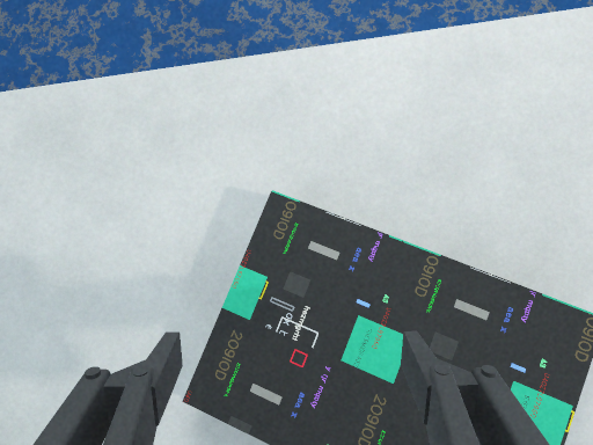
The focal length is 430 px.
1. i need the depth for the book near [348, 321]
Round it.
8 inches.
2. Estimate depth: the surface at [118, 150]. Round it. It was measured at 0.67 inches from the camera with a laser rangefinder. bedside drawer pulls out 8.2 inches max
It looks closer to 11 inches, so I'd double-check that 0.67 inches.
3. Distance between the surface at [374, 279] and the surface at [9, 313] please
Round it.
9 inches.
